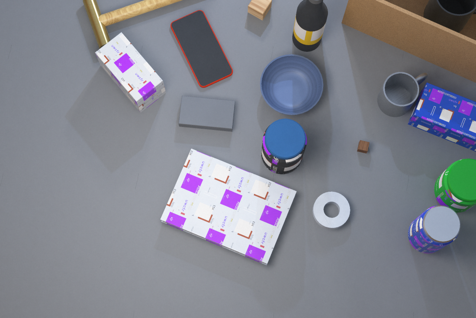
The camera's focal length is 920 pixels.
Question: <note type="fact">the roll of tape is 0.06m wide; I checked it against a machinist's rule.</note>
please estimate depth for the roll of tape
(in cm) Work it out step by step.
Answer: Actual size = 6.0 cm, as given
Edges: (314, 202), (347, 218)
Size in pixels = sqrt((347 - 314)^2 + (218 - 202)^2) = 37 px
Depth = focal length * actual size / size in pixels = 920 * 6.0 / 37 = 149.2 cm
